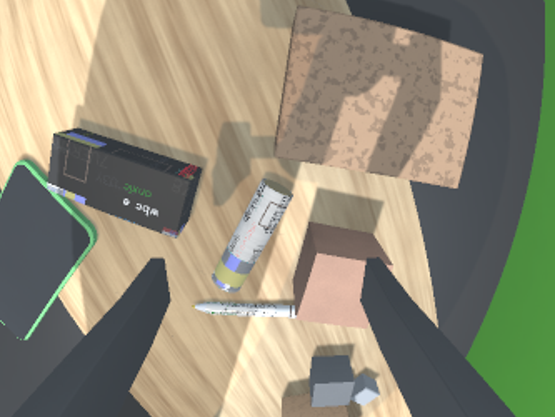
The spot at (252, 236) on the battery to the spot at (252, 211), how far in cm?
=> 1.3cm
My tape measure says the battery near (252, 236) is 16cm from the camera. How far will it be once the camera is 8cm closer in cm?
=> 8cm
